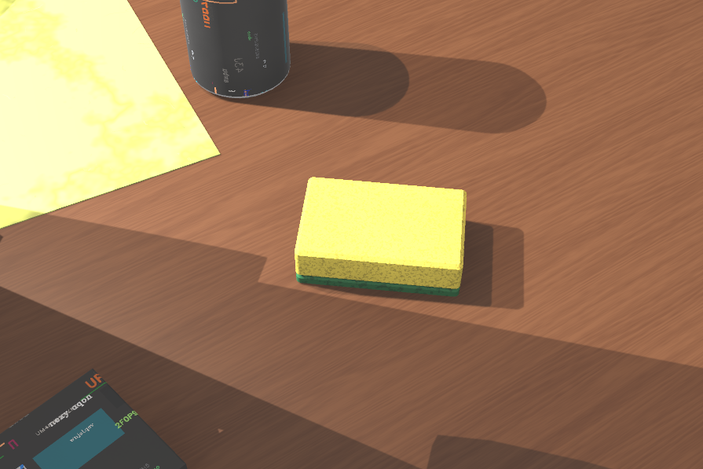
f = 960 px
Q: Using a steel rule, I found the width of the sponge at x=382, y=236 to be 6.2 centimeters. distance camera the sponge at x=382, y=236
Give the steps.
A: Physical size ≈ 6.2 cm (your figure)
Endpoints: (376, 289), (385, 183)
Apparent size = √((385 − 376)² + (289 − 183)²) = 106 px
Depth = focal length × physical size / apparent size = 960 × 6.2 / 106 = 56.2 cm
